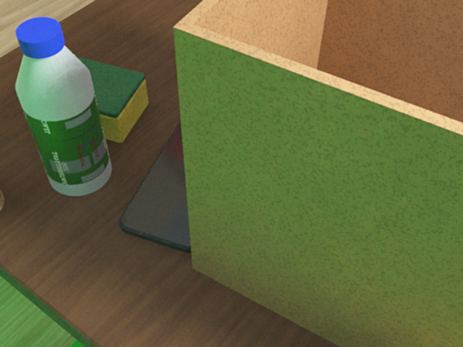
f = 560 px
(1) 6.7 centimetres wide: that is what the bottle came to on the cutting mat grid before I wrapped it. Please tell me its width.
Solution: 6.7 centimetres.
